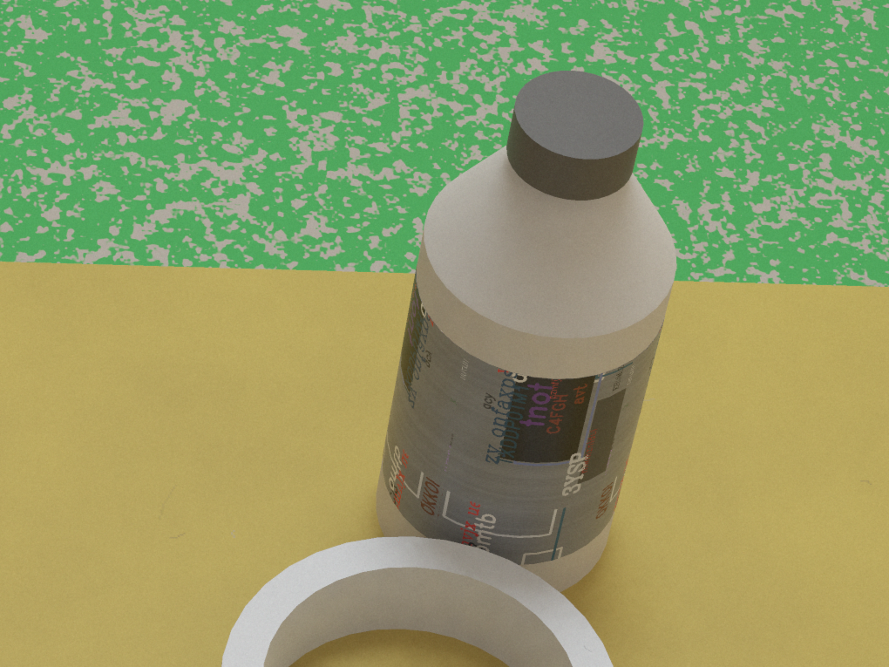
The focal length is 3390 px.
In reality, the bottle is 6 centimetres wide.
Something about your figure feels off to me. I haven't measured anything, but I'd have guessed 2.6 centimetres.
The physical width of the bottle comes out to 6 centimetres.
